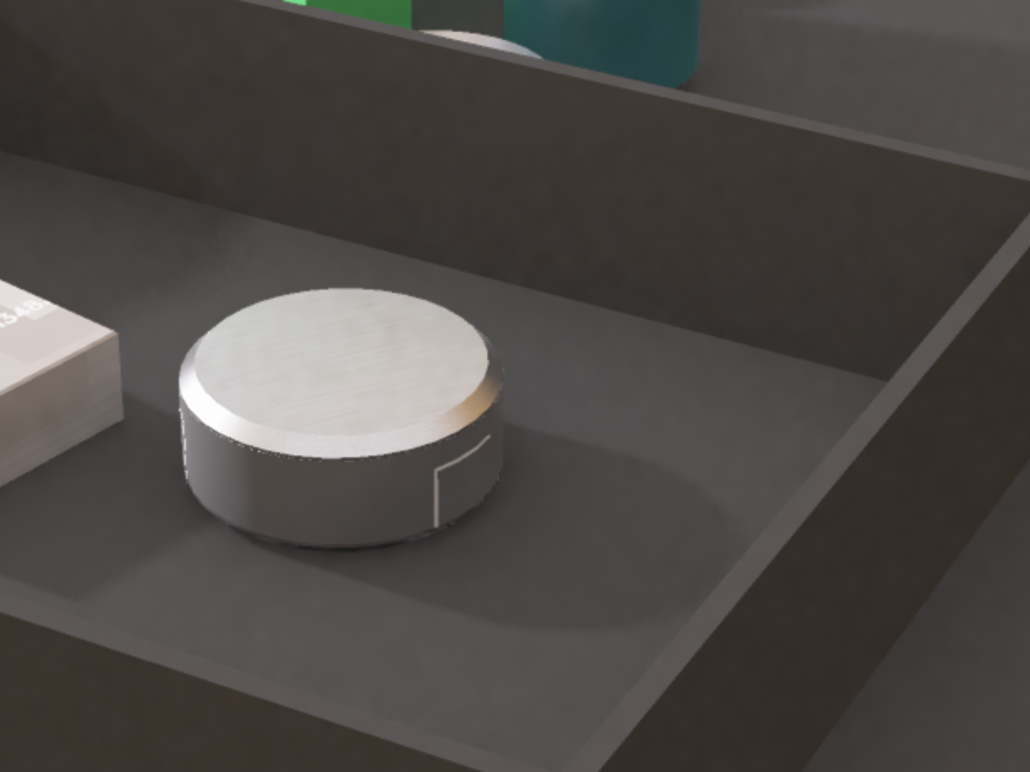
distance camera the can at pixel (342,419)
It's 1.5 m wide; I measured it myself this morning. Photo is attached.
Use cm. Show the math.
1.5 m can't be right, so I'll go by the picture.
Actual size ≈ 8.3 cm
Opposite edges: (181, 420), (501, 420)
Size in the image = 501 − 181 = 320 px
Focal length ≈ 3110 px
Distance = focal length × actual size ÷ size in the image = 3110 × 8.3 ÷ 320 = 80.7 cm
